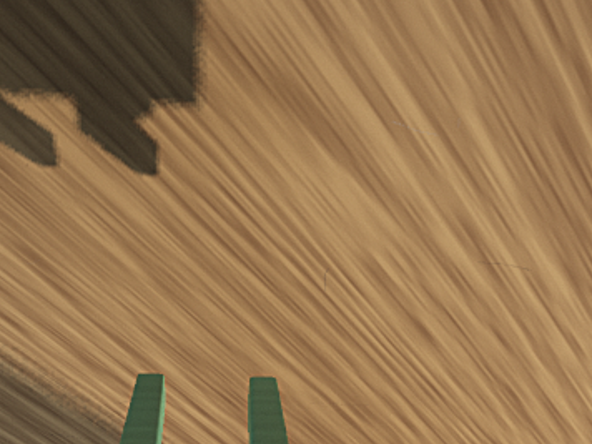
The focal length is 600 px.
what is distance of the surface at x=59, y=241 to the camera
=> 159 millimetres
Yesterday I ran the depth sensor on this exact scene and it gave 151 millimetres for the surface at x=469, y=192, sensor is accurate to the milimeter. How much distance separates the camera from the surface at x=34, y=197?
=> 149 millimetres
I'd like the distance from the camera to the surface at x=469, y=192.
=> 151 millimetres
